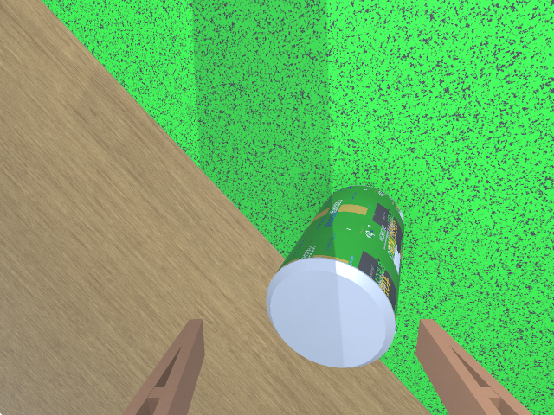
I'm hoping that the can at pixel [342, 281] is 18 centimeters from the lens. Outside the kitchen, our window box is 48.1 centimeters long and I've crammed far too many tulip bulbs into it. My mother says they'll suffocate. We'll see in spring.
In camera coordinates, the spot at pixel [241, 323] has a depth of 160.1 centimeters.
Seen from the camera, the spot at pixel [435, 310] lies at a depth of 27.8 centimeters.
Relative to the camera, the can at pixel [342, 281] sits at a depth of 15.6 centimeters.
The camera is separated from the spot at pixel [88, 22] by 29.7 centimeters.
